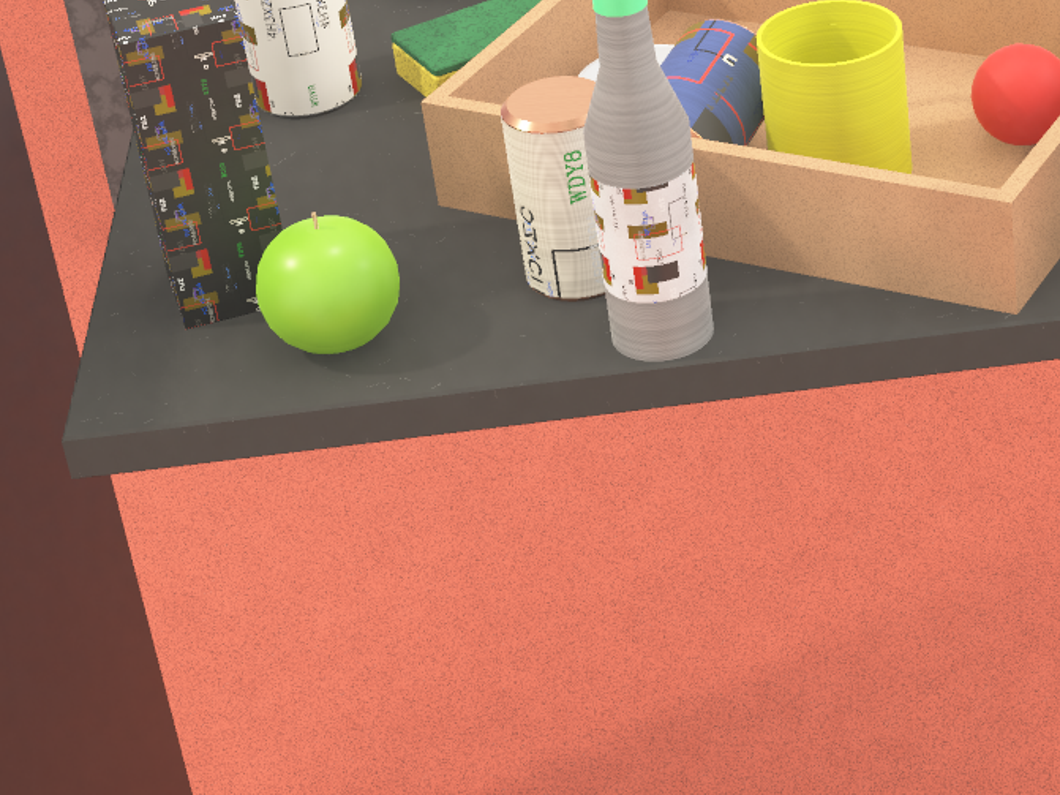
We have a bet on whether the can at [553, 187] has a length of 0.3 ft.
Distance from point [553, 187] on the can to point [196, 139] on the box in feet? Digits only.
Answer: 0.7
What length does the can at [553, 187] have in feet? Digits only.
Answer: 0.4
